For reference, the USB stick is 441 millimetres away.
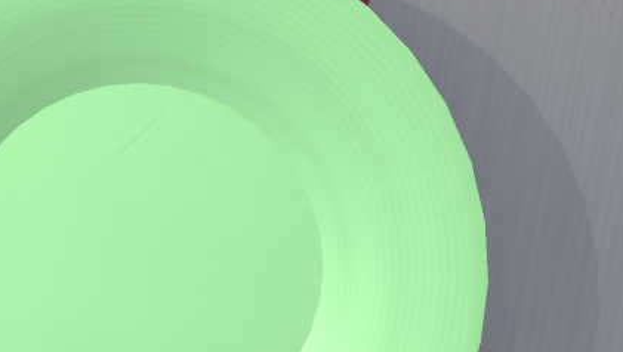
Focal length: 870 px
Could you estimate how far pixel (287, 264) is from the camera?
~199 millimetres
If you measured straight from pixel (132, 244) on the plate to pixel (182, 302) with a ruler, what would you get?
~18 millimetres
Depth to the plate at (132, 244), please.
~194 millimetres
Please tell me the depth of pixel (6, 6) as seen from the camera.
~177 millimetres
